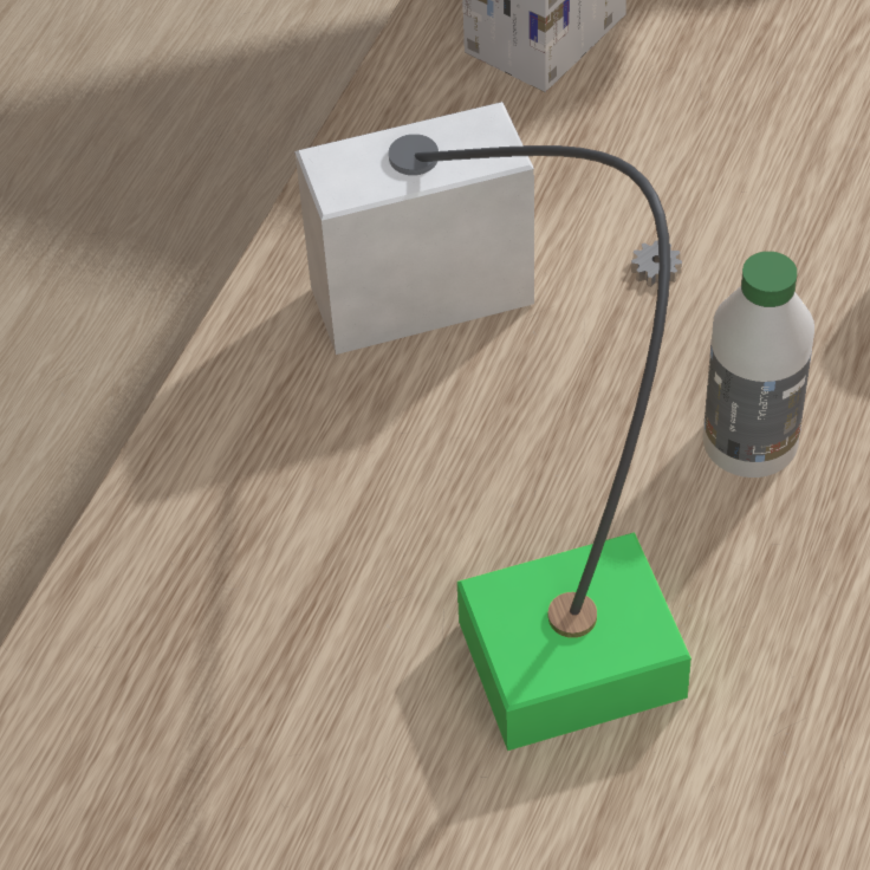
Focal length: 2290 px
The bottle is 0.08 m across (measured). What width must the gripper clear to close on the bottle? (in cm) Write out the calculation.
Actual size = 8.0 cm (as stated)
No estimate is needed, so the answer is 8.0 cm.
